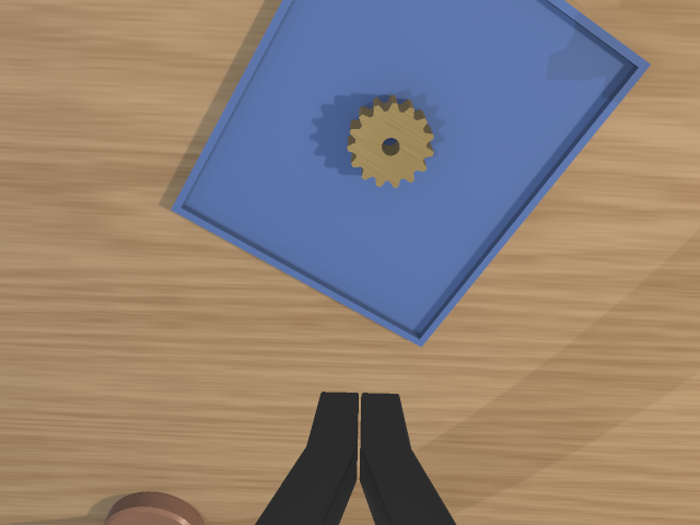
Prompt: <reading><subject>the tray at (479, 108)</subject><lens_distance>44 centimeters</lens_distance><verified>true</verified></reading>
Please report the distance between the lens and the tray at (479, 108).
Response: 44 centimeters.

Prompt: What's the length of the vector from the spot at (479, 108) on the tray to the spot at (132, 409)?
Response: 39.4 centimeters.

